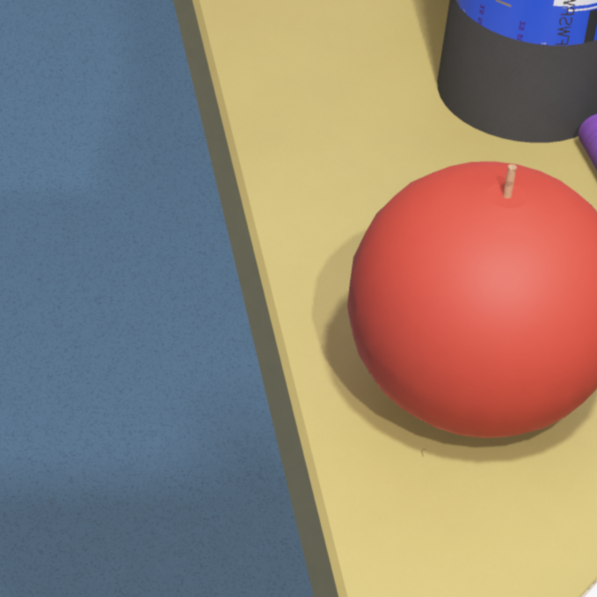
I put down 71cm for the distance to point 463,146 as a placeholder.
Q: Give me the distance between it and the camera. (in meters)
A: ~0.927 m
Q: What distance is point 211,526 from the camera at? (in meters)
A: ~2.023 m
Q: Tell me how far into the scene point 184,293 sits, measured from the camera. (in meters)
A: ~2.234 m
